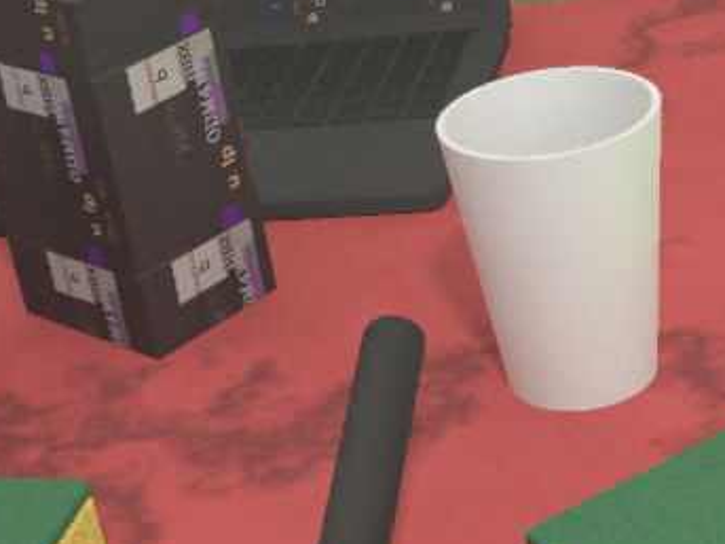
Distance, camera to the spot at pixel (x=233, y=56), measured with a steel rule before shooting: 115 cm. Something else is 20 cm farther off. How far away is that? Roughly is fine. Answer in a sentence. That comes to 135 cm.
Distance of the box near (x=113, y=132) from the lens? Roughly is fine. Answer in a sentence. Measured from the camera, the box near (x=113, y=132) is 84 cm away.
